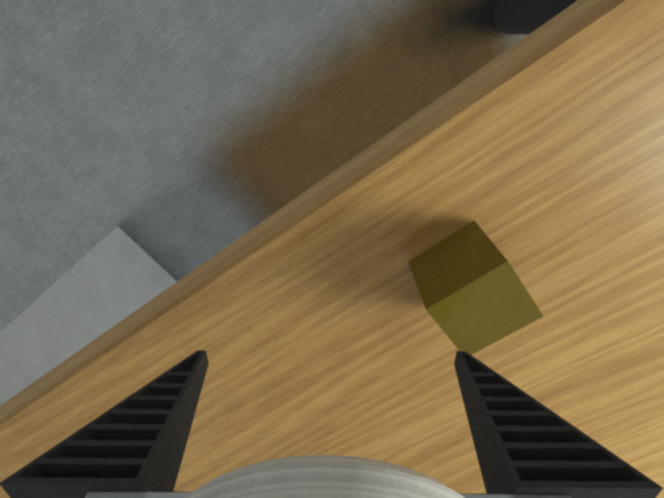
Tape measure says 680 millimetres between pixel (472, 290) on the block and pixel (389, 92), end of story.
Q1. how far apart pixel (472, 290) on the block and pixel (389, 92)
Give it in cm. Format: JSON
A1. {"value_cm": 68}

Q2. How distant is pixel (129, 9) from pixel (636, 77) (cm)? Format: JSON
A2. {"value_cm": 76.9}

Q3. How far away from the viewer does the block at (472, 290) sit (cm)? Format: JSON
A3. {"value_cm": 11.9}

